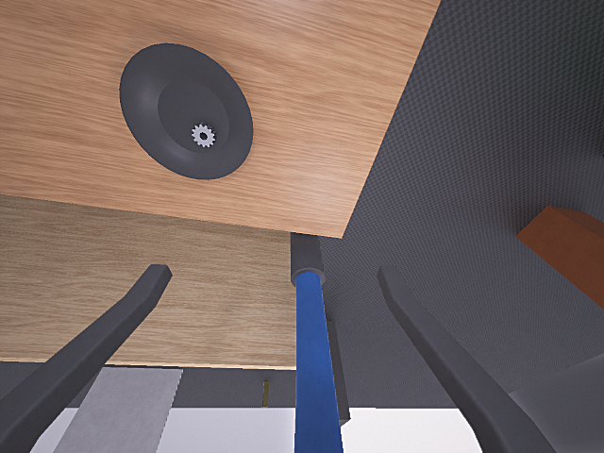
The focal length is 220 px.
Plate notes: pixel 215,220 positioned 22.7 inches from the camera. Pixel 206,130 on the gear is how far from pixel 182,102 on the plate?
about 2.3 inches
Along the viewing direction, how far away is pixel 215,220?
22.7 inches
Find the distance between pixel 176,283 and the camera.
about 33.2 inches
